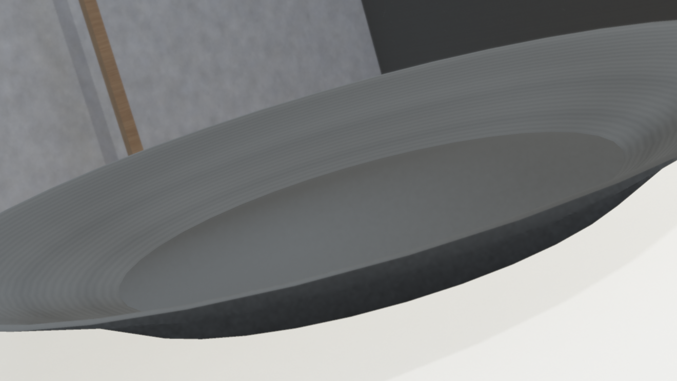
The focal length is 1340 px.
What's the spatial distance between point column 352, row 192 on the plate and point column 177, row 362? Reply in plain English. Straight-line distance, point column 352, row 192 on the plate to point column 177, row 362: 10.2 cm.
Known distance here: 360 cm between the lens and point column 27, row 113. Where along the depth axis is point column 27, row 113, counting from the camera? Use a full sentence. Seen from the camera, point column 27, row 113 lies at a depth of 360 cm.
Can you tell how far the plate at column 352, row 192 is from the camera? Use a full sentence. The camera is separated from the plate at column 352, row 192 by 36.4 cm.
